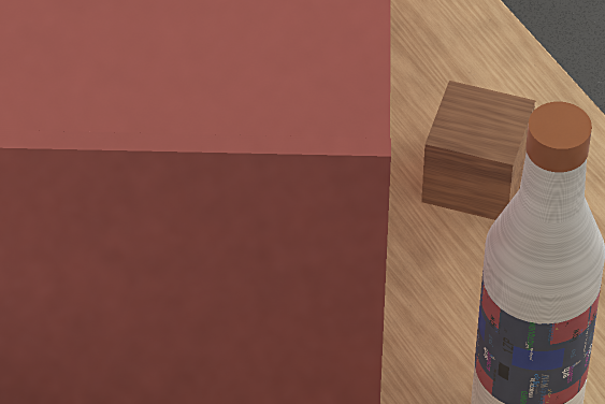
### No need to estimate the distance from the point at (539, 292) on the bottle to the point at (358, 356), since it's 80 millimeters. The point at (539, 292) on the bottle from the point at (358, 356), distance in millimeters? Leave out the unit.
80

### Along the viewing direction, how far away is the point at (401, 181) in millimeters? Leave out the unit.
1257

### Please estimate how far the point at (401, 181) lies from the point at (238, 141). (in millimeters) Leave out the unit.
294

